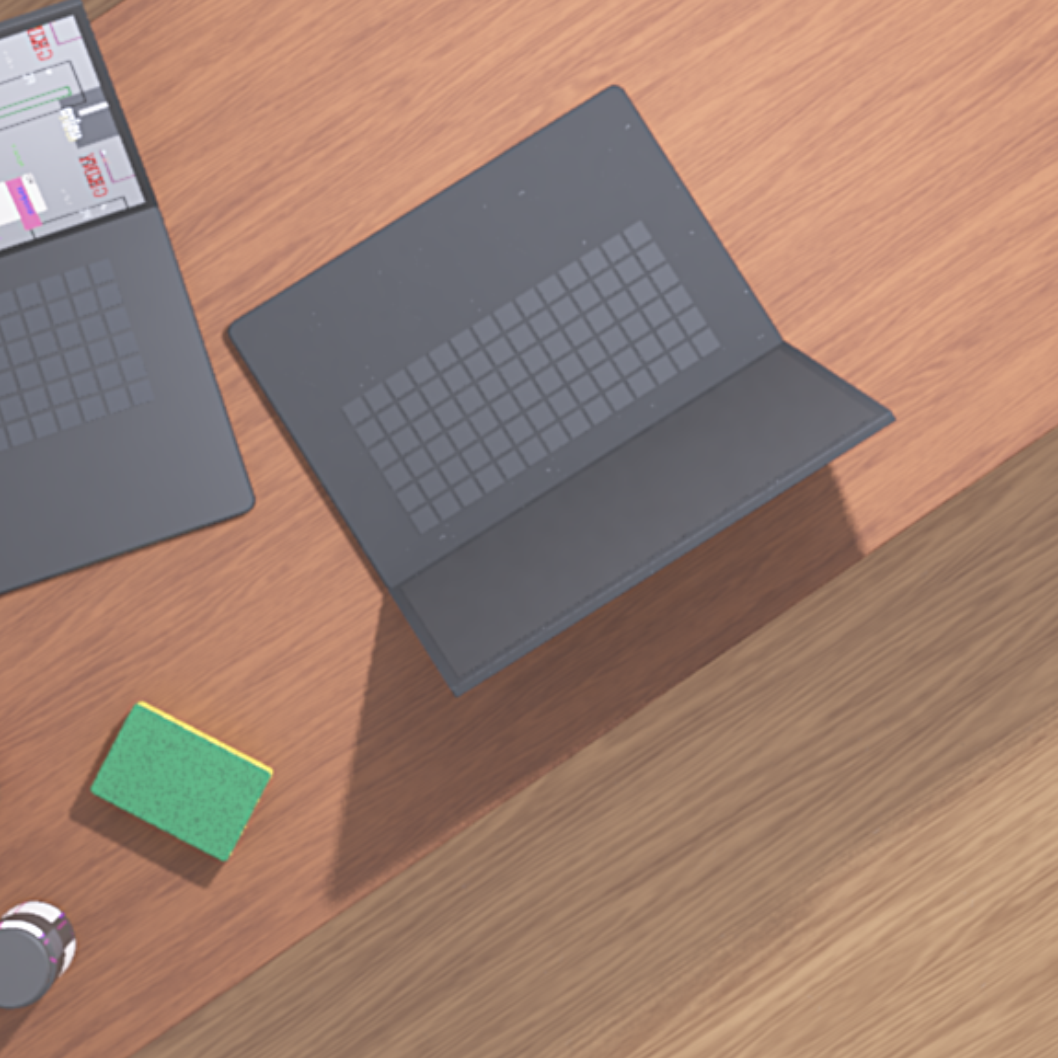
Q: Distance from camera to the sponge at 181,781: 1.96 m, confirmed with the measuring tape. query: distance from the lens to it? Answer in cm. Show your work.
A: Depth = 196.0 cm (as stated)
There's nothing to calculate: the depth is 196.0 cm.
